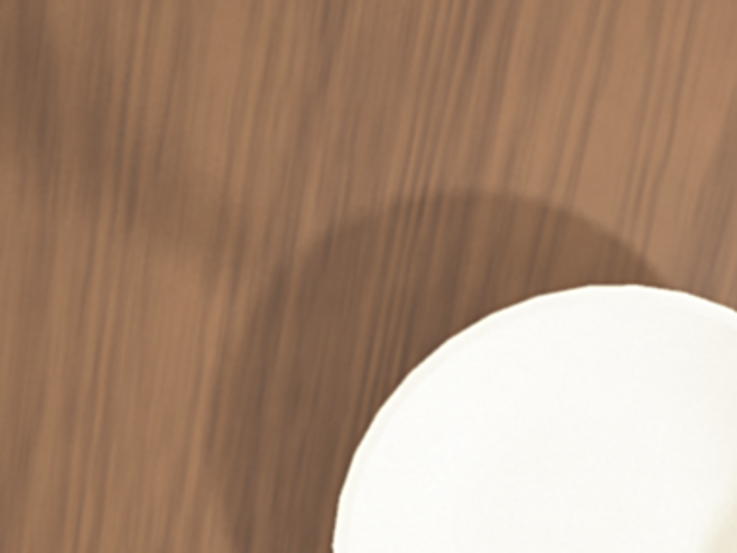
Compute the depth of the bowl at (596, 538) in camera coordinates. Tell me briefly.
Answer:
0.211 metres or so.
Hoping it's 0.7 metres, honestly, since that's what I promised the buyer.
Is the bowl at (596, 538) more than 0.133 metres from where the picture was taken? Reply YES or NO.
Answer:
YES.
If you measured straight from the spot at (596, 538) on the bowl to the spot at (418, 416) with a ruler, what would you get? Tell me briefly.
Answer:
They're about 0.06 metres apart.
